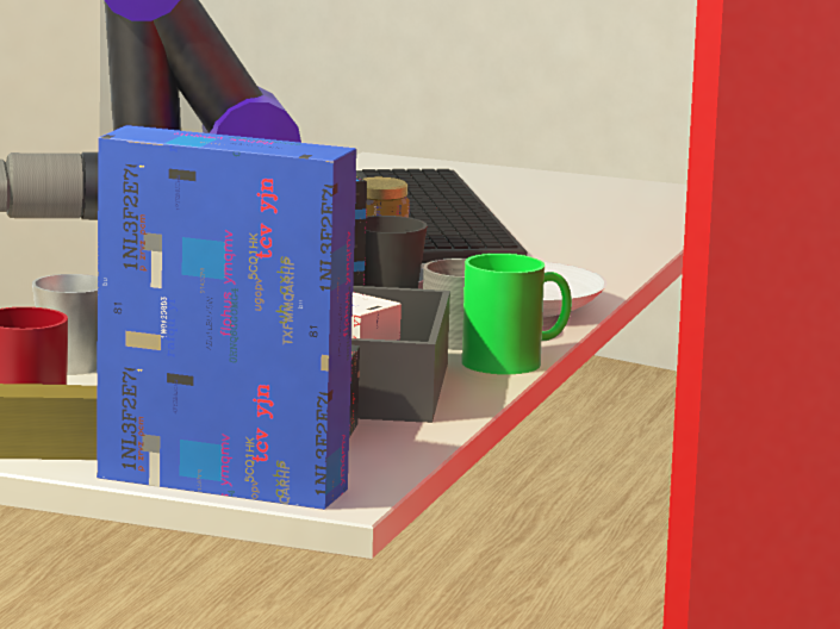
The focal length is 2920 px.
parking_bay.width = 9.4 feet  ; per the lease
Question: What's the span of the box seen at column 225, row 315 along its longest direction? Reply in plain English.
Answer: 1 foot end to end.

